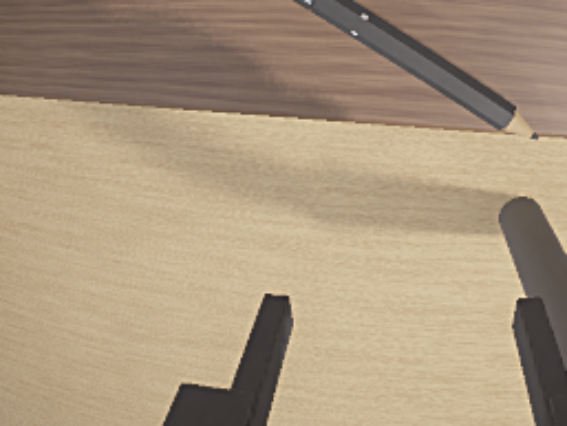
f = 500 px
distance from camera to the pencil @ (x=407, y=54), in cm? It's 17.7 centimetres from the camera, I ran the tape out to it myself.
17.7
